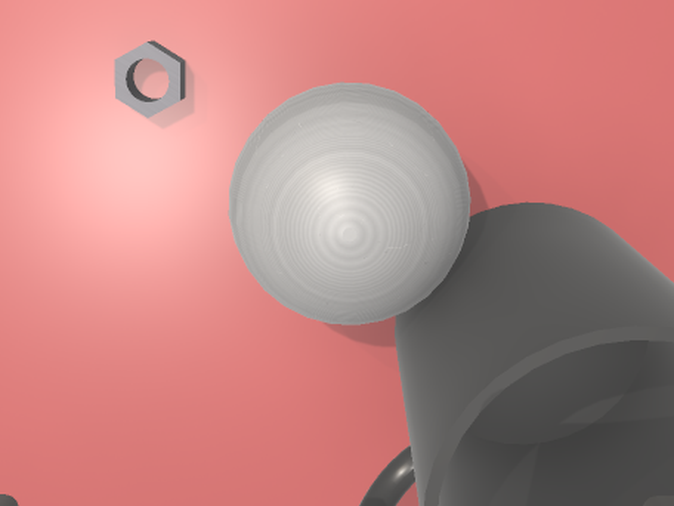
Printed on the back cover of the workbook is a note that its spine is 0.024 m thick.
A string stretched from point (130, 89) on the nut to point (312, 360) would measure 0.105 m.
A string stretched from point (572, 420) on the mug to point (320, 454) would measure 0.086 m.
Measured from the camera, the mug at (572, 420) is 0.301 m away.
